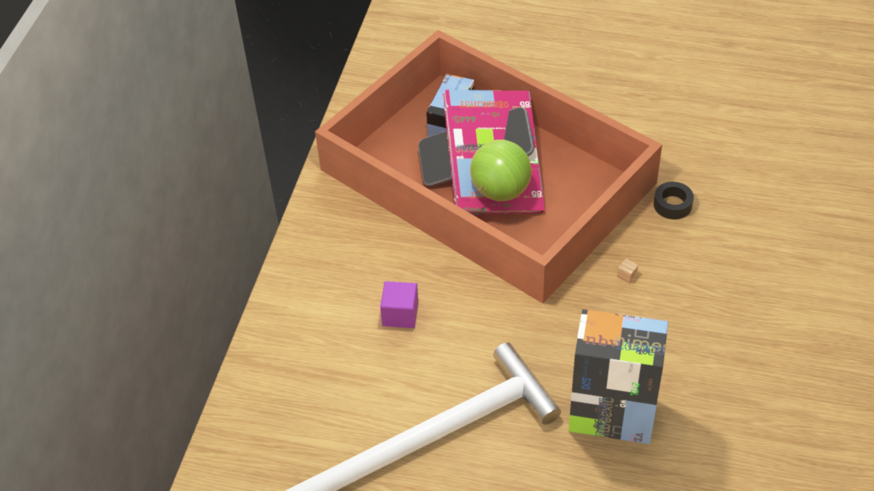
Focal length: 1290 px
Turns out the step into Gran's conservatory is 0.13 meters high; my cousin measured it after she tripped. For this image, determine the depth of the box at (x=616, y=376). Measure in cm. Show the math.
True size ≈ 9.3 cm
Edge pixels: (573, 370), (659, 382)
Size in the image = sqrt((659 - 573)^2 + (382 - 370)^2) = 87 px
Distance from the camera = focal length * true size / size in the image = 1290 * 9.3 / 87 = 137.9 cm
